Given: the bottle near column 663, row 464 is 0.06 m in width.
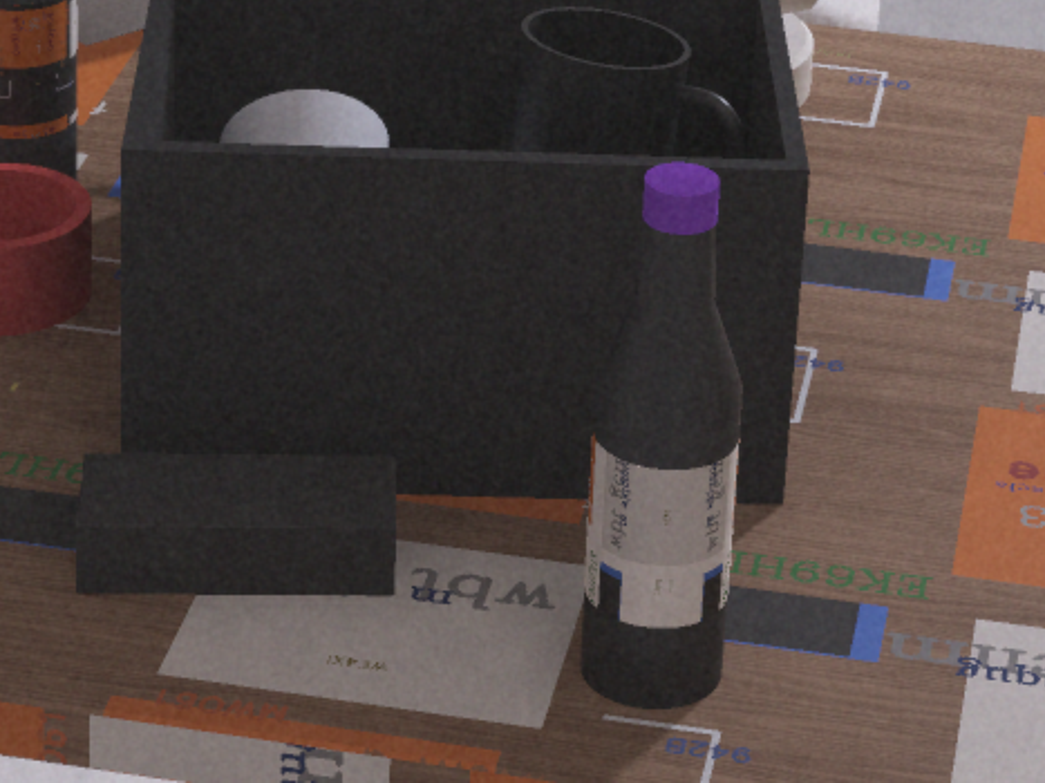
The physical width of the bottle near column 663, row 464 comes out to 0.06 m.
